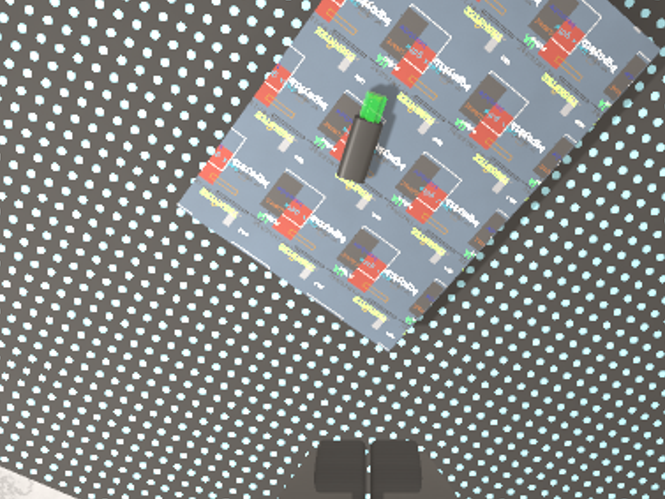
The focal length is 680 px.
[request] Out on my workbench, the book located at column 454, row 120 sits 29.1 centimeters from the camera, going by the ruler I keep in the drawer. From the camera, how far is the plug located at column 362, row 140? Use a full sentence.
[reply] In camera coordinates, the plug located at column 362, row 140 has a depth of 28.6 centimeters.
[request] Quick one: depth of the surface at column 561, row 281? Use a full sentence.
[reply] In camera coordinates, the surface at column 561, row 281 has a depth of 34.5 centimeters.
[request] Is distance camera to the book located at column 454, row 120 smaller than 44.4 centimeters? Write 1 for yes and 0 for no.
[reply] 1
